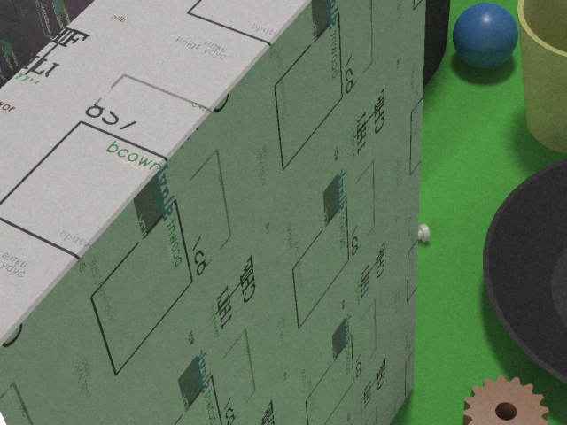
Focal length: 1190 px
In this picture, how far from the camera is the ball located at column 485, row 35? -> 0.71 meters
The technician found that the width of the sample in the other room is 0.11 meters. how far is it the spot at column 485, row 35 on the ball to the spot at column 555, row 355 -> 0.22 meters
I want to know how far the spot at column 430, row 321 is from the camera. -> 0.62 meters
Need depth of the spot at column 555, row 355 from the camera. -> 0.58 meters
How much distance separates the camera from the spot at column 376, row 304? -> 0.49 meters
